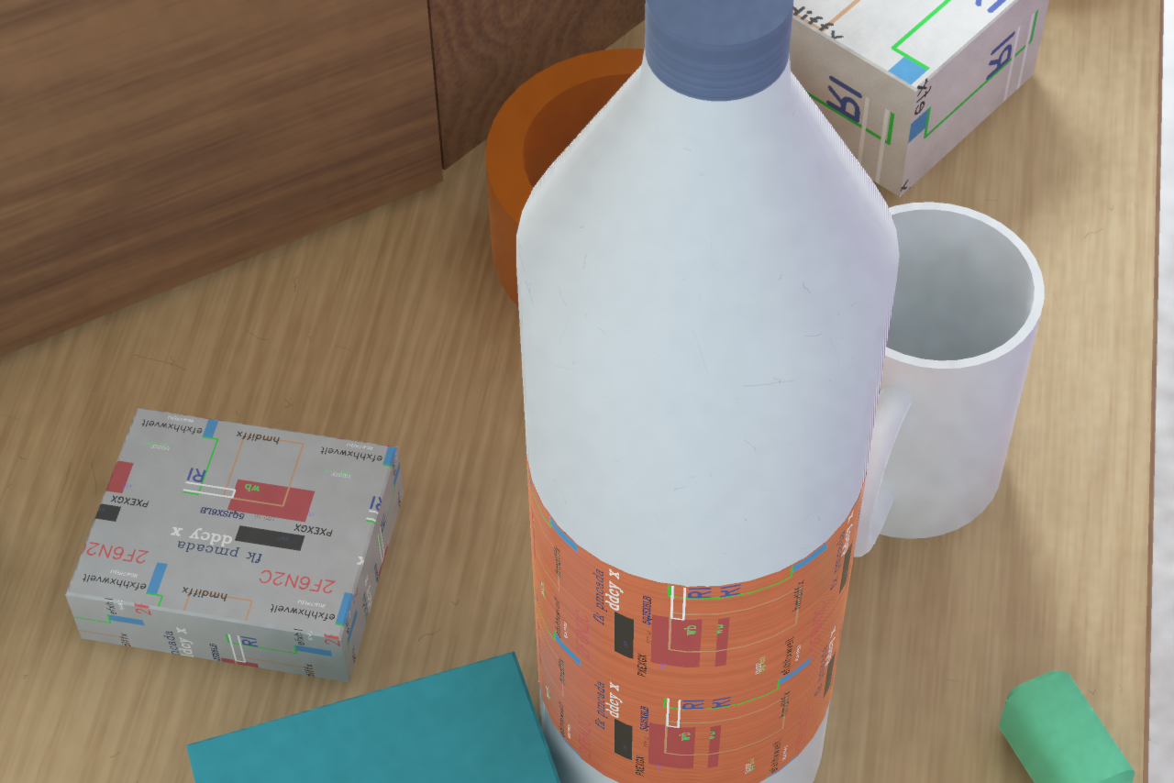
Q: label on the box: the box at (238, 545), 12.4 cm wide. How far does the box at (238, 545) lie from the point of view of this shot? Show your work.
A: True size = 12.4 cm, as given
Endpoints: (94, 518), (382, 566)
Size in pixels = sqrt((382 - 94)**2 + (566 - 518)**2) = 292 px
Focal length ~ 2250 px
Depth = focal length * true size / size in pixels = 2250 * 12.4 / 292 = 95.5 cm
